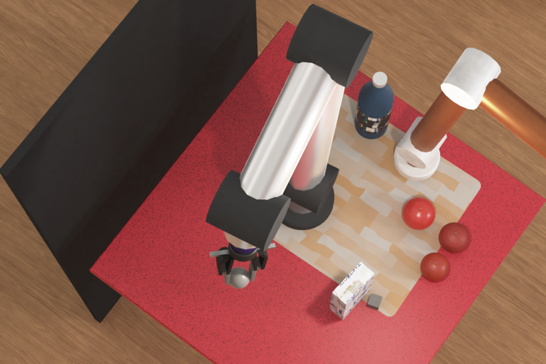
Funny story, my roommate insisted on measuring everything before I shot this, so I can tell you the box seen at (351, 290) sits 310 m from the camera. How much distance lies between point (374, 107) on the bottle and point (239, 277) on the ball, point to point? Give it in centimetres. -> 53 cm
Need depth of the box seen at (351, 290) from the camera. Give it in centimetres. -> Roughly 309 cm. The 310 m figure must have the wrong number or unit.
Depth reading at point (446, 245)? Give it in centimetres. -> 325 cm
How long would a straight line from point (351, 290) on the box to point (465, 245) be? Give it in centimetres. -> 32 cm
